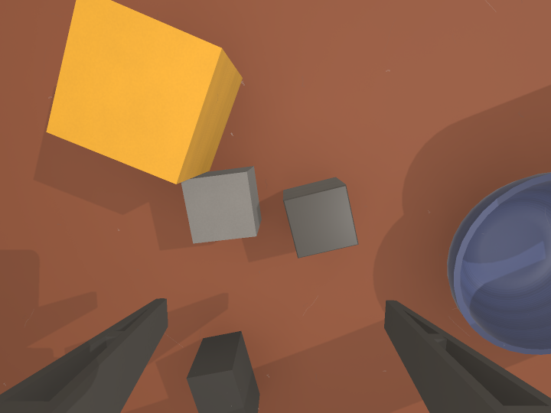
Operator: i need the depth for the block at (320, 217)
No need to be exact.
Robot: about 5in
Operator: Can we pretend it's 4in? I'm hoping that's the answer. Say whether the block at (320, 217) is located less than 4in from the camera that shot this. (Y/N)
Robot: N
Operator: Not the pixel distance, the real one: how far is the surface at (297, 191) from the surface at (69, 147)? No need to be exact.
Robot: about 5in
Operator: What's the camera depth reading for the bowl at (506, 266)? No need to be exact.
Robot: about 7in
